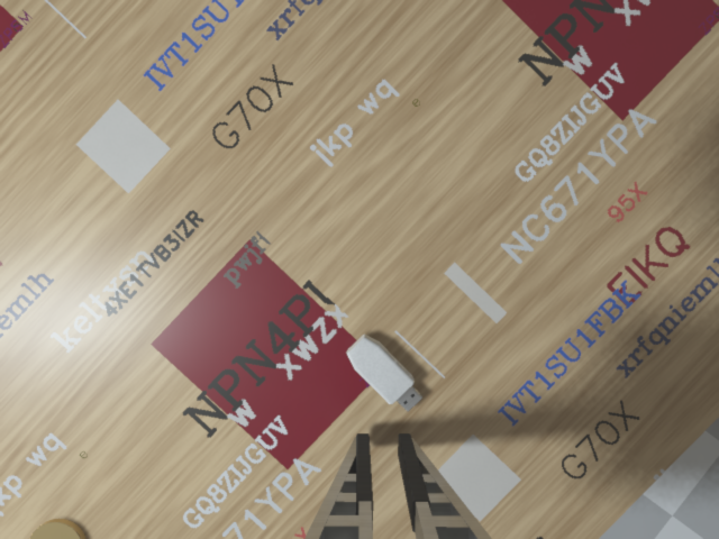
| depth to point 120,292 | 4.8 in. |
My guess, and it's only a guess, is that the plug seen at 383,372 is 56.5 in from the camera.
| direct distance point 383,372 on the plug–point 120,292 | 4 in. |
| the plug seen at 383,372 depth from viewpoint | 4.6 in. |
